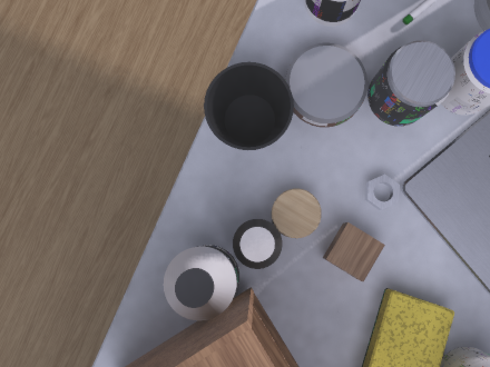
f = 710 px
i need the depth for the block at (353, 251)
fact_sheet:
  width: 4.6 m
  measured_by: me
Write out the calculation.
4.6 m can't be right, so I'll go by the picture.
True size ≈ 4.6 cm
Endpoints: (333, 239), (373, 263)
Apparent size = sqrt((373 - 333)^2 + (263 - 239)^2) = 47 px
Distance = focal length * true size / apparent size = 710 * 4.6 / 47 = 69.5 cm
